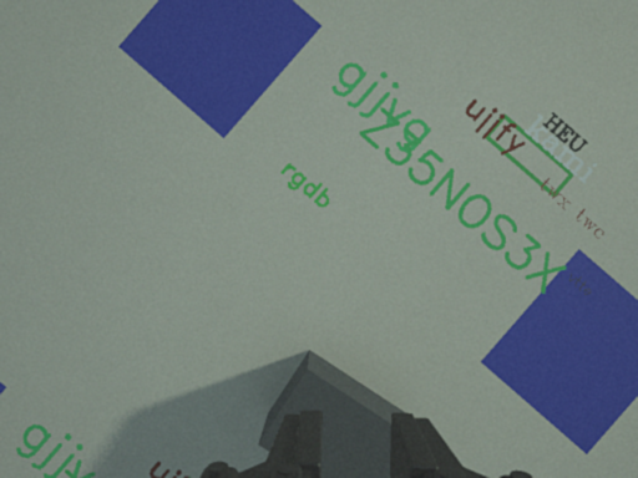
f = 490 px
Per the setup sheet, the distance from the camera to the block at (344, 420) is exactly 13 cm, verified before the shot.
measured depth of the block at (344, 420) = 13 cm
